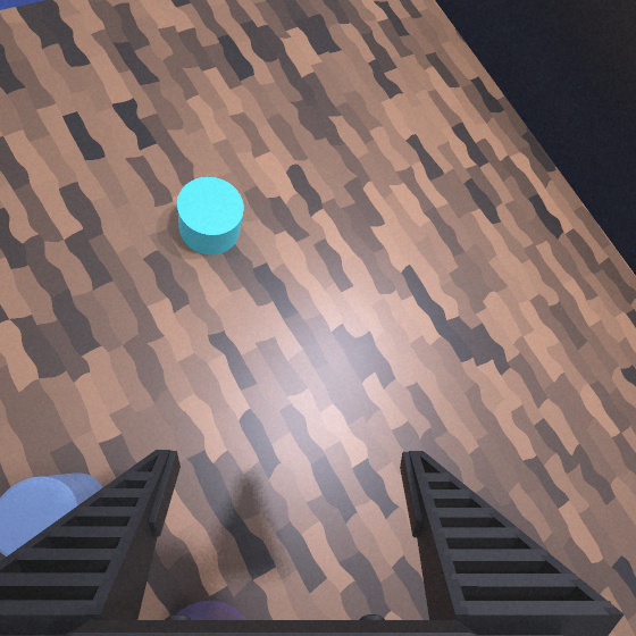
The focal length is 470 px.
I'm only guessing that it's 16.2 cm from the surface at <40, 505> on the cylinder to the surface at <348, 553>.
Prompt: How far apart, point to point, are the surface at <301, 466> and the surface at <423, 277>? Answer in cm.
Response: Straight line: 15.3 cm.

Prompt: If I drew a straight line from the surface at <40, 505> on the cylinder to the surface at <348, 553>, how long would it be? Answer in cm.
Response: Roughly 16.3 cm in a straight line.

